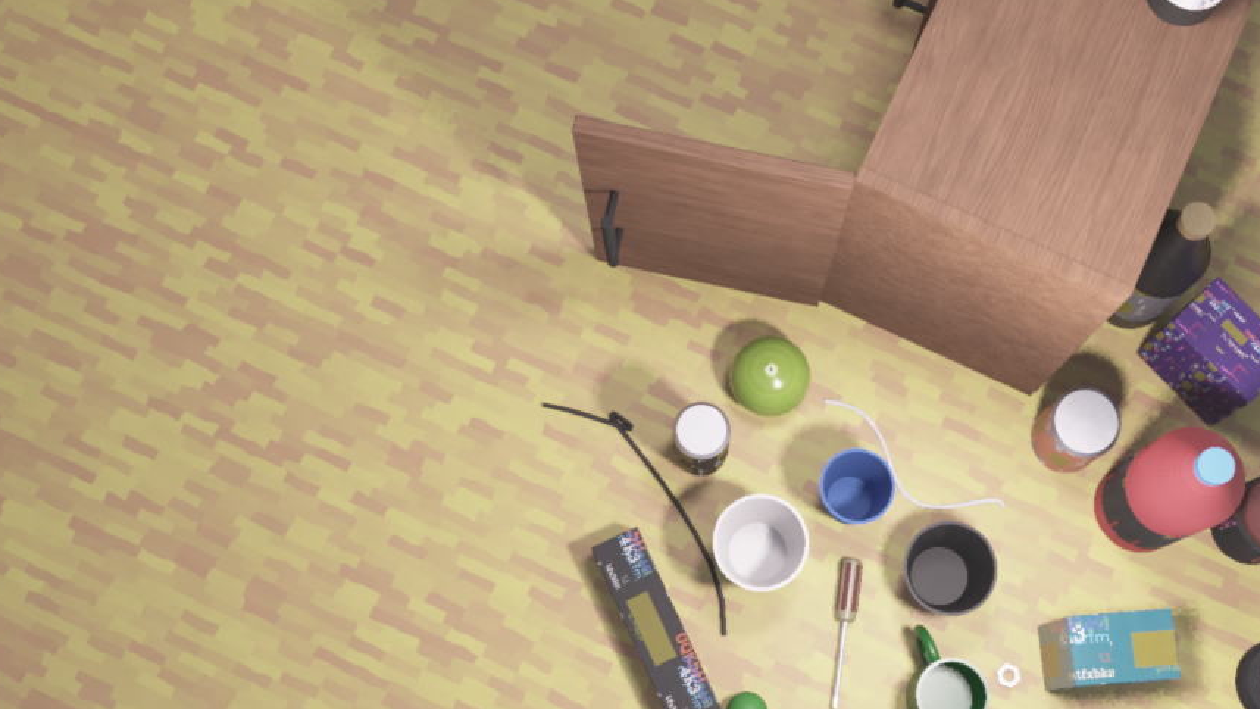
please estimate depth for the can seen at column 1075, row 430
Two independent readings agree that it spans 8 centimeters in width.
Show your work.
Actual size ≈ 8.0 cm (as stated)
Edges: (1050, 405), (1100, 455)
Size in the image = √((1100 − 1050)² + (455 − 405)²) = 71 px
Focal length ≈ 2110 px
Distance from the camera = focal length × actual size ÷ size in the image = 2110 × 8.0 ÷ 71 = 237.7 cm
